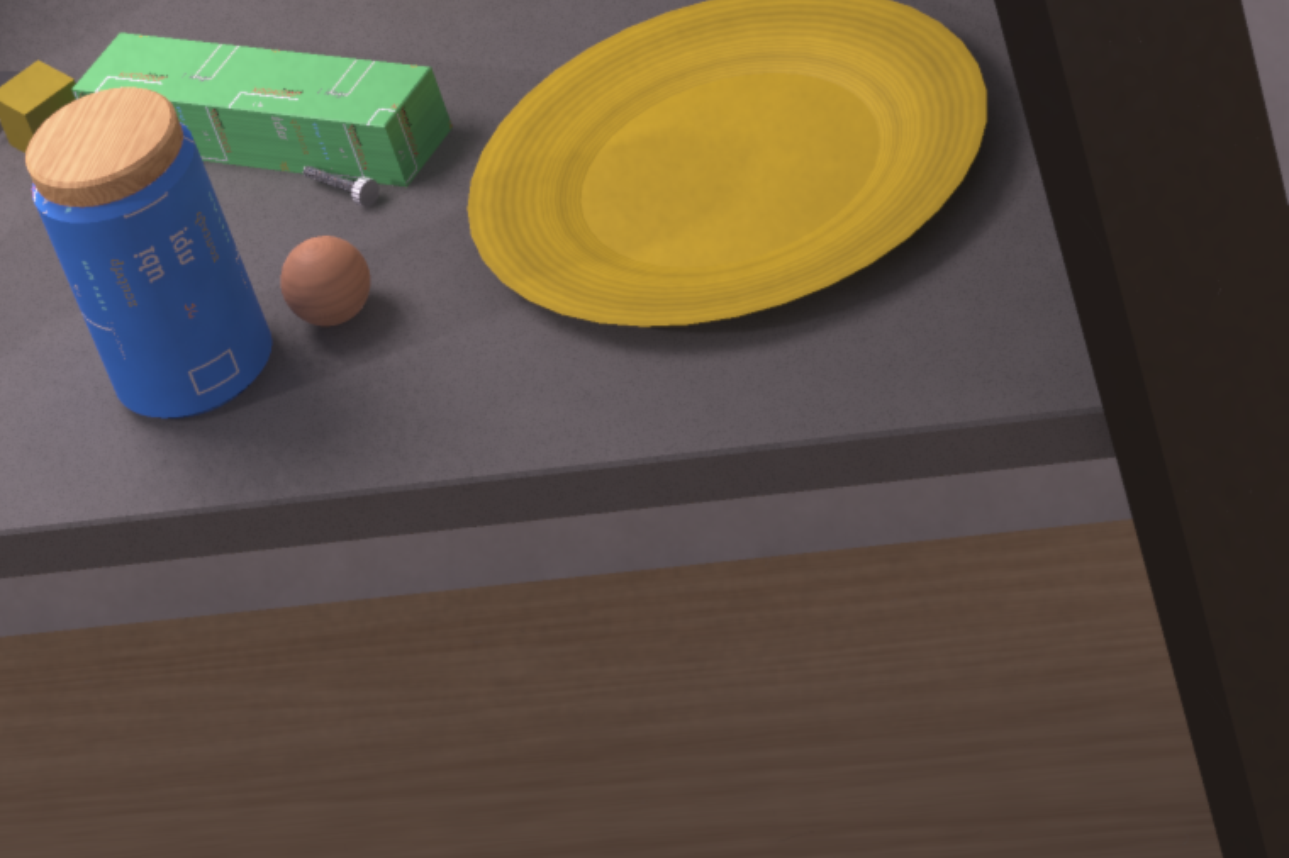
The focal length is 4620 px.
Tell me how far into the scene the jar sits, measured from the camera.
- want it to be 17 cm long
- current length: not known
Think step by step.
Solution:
True size: about 15.9 cm
Opposite edges: (84, 96), (209, 410)
Apparent size = sqrt((209 - 84)^2 + (410 - 96)^2) = 338 px
Distance = focal length * true size / apparent size = 4620 * 15.9 / 338 = 217.3 cm
